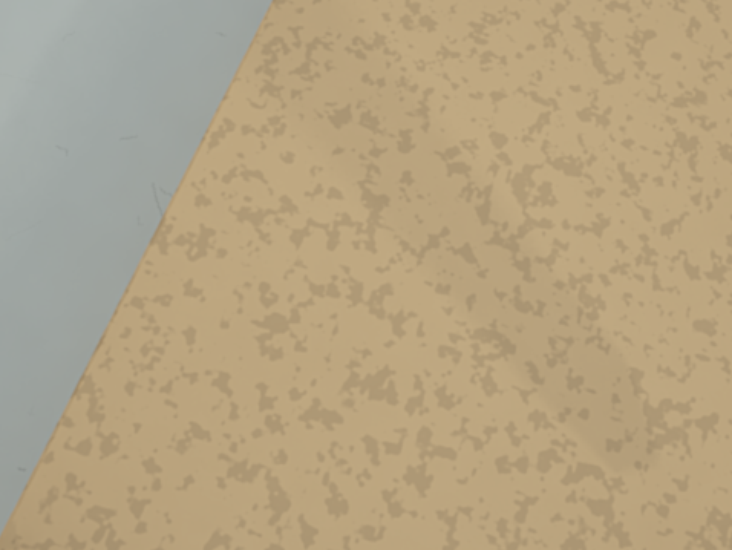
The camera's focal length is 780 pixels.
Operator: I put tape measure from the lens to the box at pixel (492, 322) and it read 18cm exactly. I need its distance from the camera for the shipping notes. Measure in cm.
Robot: The stated value is 18cm.
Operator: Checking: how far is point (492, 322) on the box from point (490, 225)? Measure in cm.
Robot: Straight line: 2.5cm.
